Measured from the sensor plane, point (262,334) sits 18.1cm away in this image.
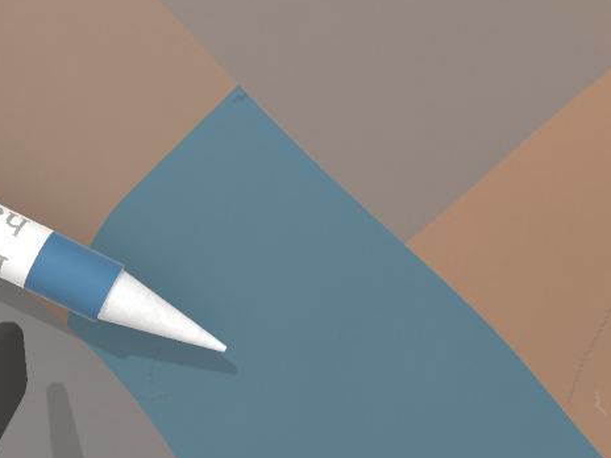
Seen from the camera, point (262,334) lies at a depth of 18.1cm.
